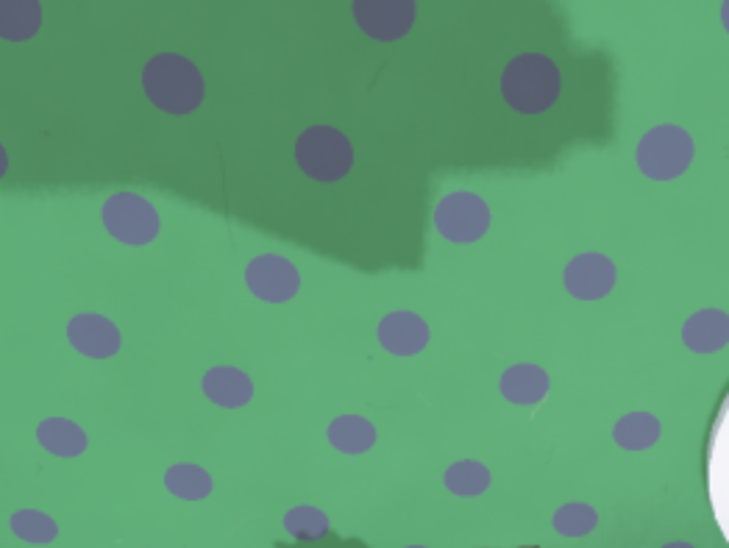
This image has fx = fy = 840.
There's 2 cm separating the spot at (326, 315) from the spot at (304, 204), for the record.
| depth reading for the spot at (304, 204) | 14 cm. |
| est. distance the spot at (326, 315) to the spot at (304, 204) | 2 cm. |
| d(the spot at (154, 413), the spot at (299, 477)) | 3 cm. |
